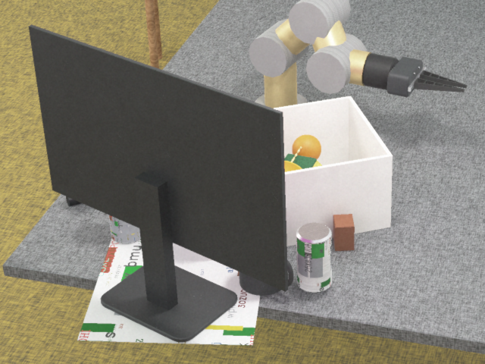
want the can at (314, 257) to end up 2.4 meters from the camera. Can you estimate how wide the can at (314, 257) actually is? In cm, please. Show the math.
Depth ≈ 235.2 cm
Edge pixels: (297, 257), (331, 257)
Apparent size = 331 − 297 = 34 px
Focal length ≈ 1260 px
Actual size = depth × apparent size ÷ focal length = 235.2 × 34 ÷ 1260 = 6.3 cm
